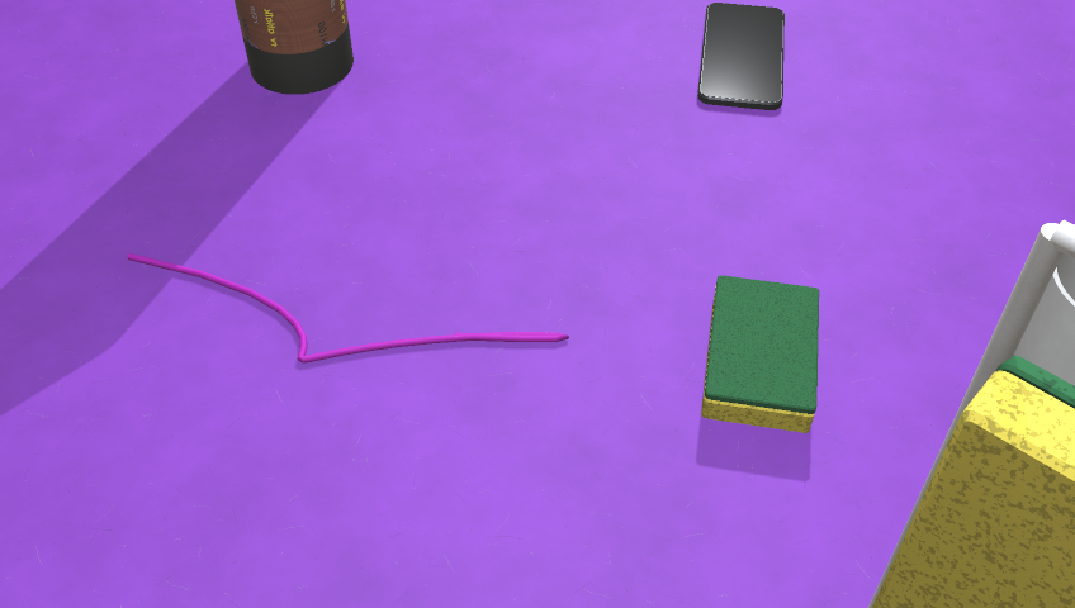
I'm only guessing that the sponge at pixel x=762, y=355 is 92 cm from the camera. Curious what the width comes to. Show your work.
Distance: about 71.5 cm
Edge pixels: (709, 348), (816, 360)
Size in the image = sqrt((816 - 709)^2 + (360 - 348)^2) = 108 px
Focal length: about 1130 px
Real size = distance * size in the image / focal length = 71.5 * 108 / 1130 = 6.8 cm
